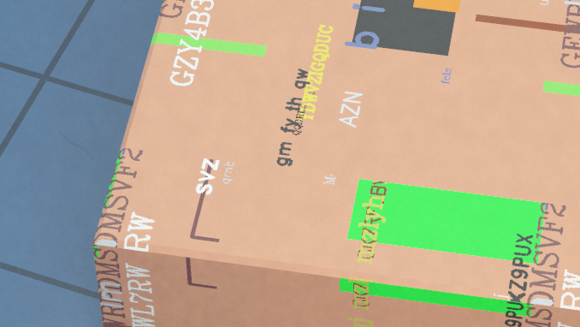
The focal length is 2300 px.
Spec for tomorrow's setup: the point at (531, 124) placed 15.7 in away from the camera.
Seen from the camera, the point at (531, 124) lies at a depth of 13 in.
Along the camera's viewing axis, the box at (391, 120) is 13.1 in out.
